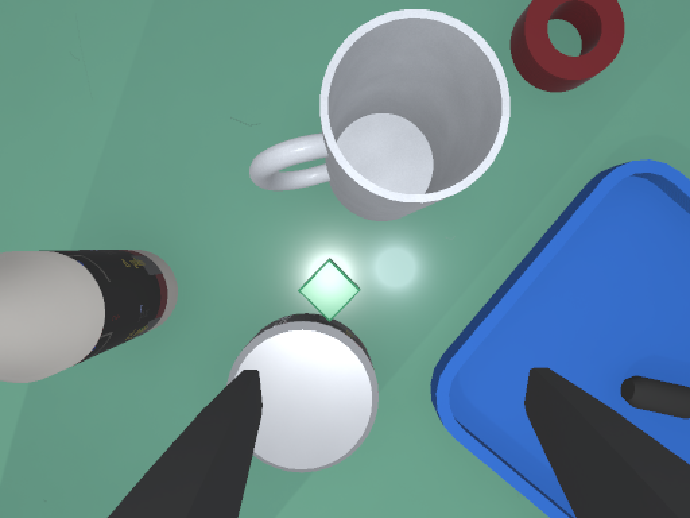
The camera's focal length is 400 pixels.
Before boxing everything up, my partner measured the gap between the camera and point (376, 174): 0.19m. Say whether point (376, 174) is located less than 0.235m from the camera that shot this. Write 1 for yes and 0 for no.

1

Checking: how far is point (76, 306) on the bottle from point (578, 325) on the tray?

0.212m

